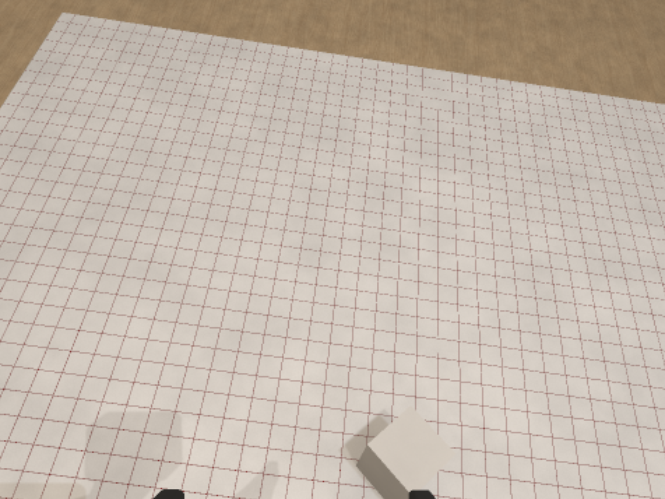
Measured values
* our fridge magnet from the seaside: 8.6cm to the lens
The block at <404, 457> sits 32cm from the camera.
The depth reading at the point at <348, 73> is 60cm.
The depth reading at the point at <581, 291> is 46cm.
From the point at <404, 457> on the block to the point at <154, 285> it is 23cm.
